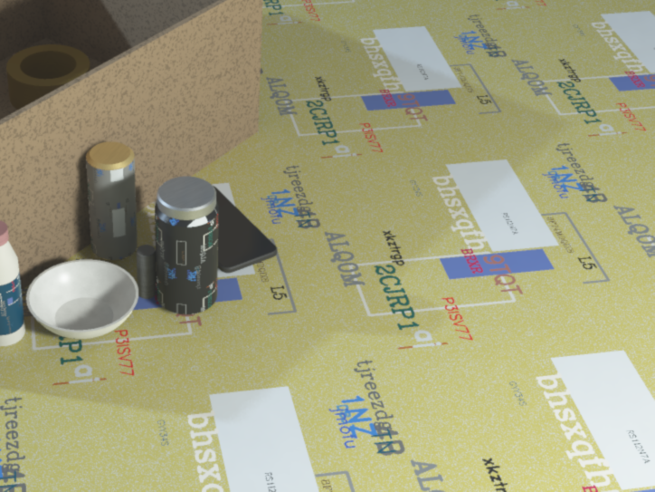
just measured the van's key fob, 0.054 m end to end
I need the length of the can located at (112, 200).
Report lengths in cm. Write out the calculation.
Distance ~ 141.9 cm
Edge pixels: (109, 141), (113, 260)
Size in the image = sqrt((113 - 109)**2 + (260 - 141)**2) = 119 px
Focal length ~ 1260 px
Real size = distance * size in the image / focal length = 141.9 * 119 / 1260 = 13.4 cm
